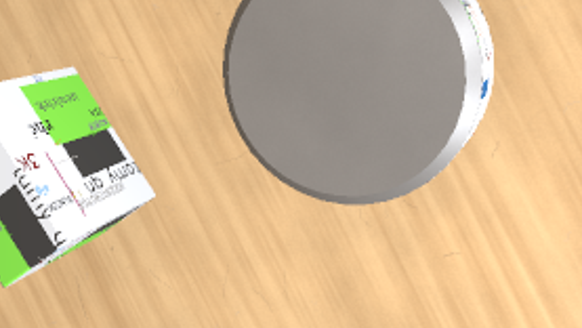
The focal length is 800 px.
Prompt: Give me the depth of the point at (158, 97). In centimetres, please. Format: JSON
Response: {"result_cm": 31.9}

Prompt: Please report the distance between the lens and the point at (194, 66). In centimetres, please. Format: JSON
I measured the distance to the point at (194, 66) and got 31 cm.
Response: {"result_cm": 31}

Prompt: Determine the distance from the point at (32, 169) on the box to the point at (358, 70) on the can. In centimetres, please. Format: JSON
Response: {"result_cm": 12}

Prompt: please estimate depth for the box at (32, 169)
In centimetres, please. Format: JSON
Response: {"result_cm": 27.7}

